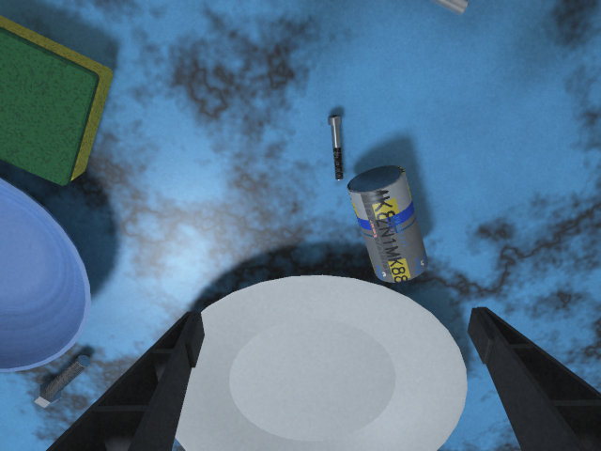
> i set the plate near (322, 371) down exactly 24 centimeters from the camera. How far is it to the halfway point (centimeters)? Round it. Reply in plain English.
Going by the figure you gave, it's 12 centimeters.
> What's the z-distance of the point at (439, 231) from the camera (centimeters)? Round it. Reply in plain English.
Depth: 20 centimeters.
